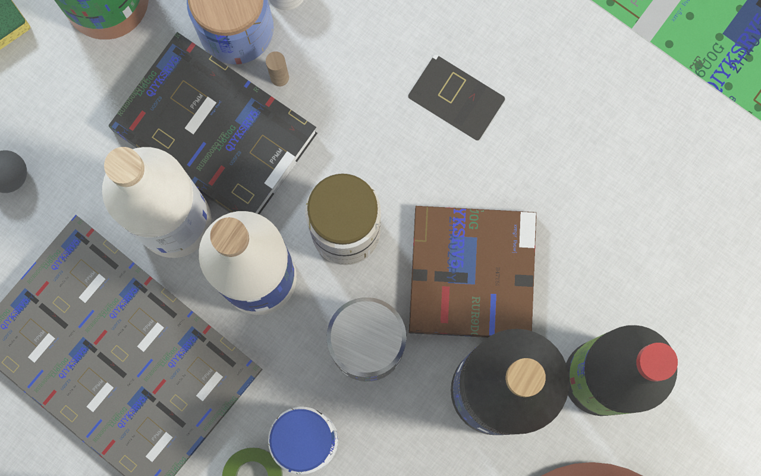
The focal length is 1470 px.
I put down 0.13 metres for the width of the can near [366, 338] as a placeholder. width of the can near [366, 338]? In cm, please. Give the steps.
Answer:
Depth ≈ 135.6 cm
Edge pixels: (326, 339), (406, 339)
Size in the image = 406 - 326 = 80 px
True size = depth × size in the image / focal length = 135.6 × 80 / 1470 = 7.4 cm
